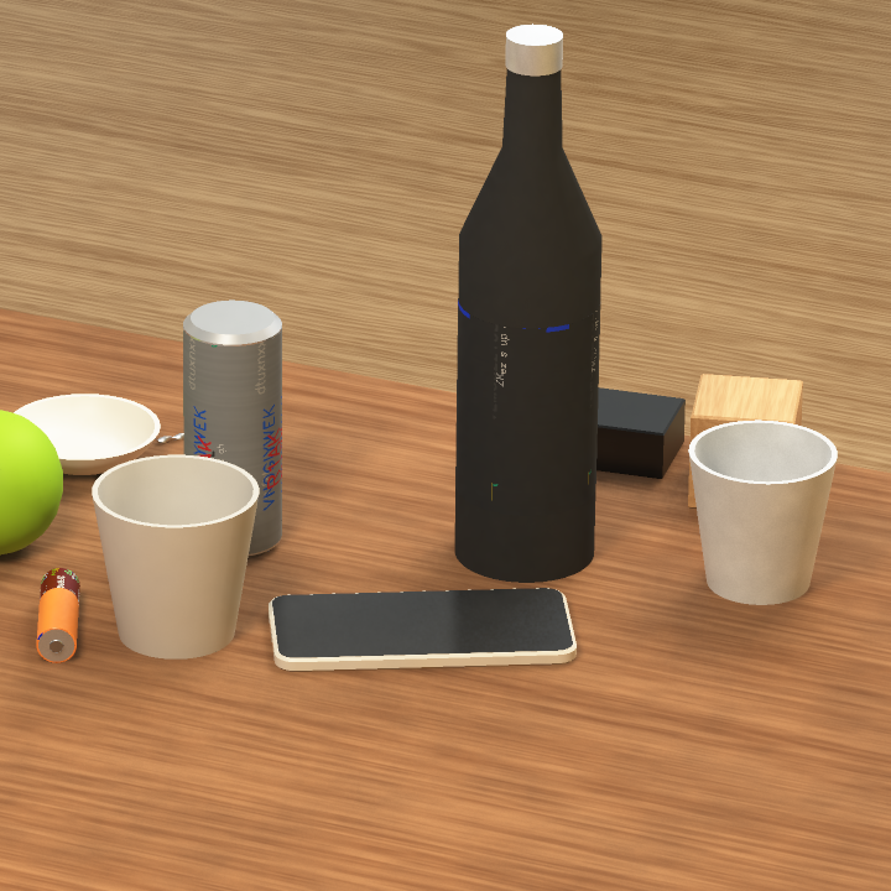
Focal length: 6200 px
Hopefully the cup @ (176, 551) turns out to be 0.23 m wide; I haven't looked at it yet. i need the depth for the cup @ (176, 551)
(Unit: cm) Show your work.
True span ≈ 7.4 cm
Opposite edges: (104, 557), (246, 557)
Apparent span = 246 − 104 = 142 px
Distance = focal length × true span / apparent span = 6200 × 7.4 / 142 = 323.1 cm
